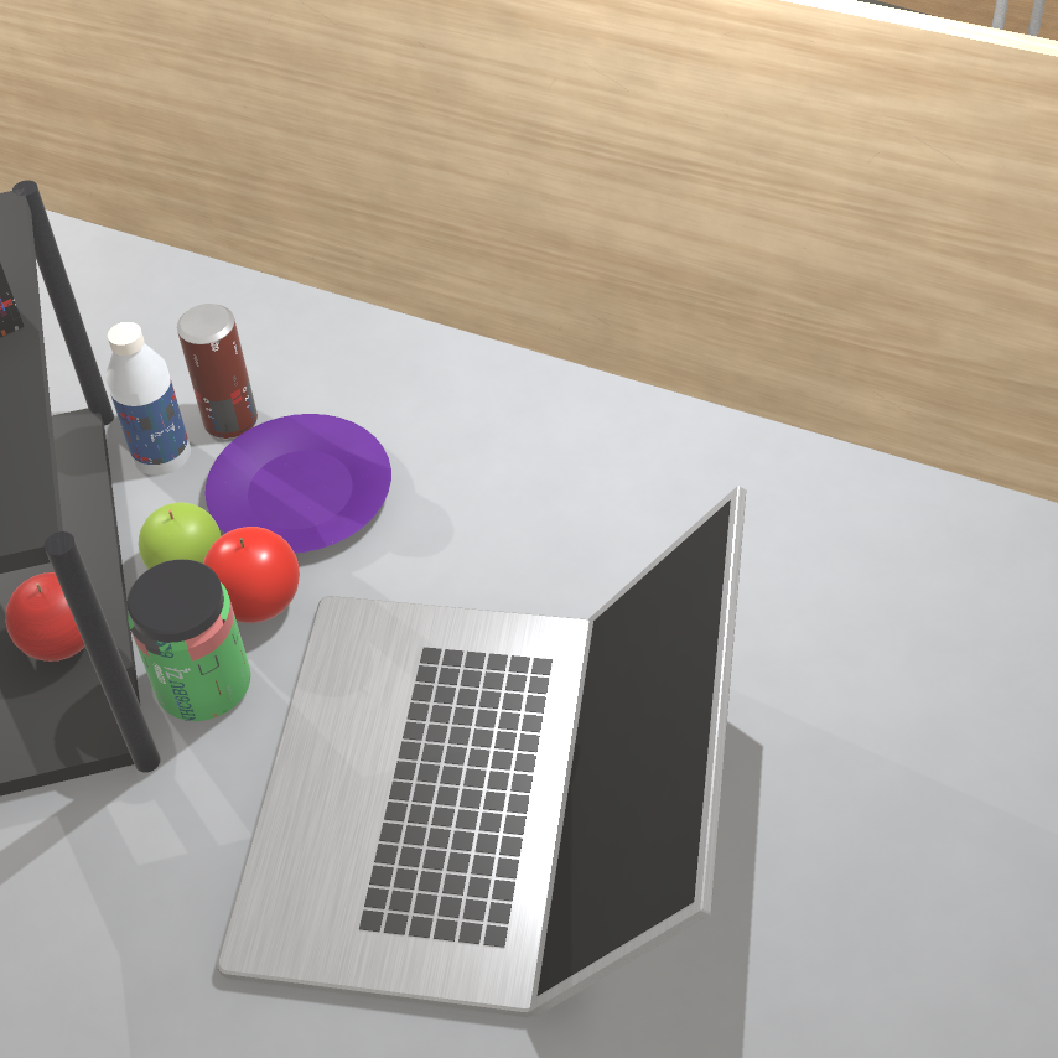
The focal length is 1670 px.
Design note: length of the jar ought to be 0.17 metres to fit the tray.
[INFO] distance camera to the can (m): 1.54
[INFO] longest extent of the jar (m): 0.14
